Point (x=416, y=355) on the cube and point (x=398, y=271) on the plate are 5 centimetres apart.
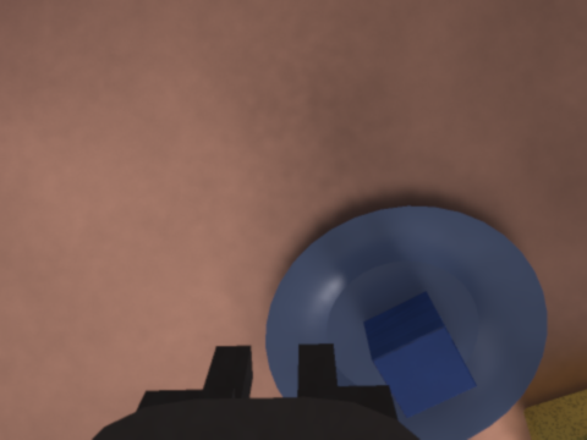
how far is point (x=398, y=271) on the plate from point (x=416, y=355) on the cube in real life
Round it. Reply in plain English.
It's 5 centimetres.
